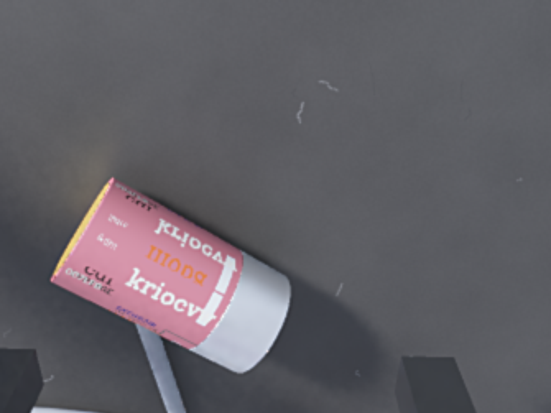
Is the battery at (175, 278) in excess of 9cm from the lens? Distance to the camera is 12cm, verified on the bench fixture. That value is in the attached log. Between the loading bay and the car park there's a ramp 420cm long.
Yes

